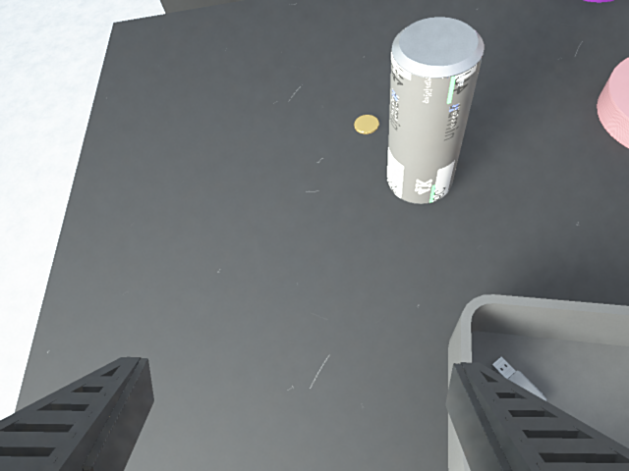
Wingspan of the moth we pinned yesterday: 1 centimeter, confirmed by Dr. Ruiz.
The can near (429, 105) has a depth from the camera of 27 centimeters.
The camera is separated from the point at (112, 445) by 8 centimeters.
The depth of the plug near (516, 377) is 27 centimeters.
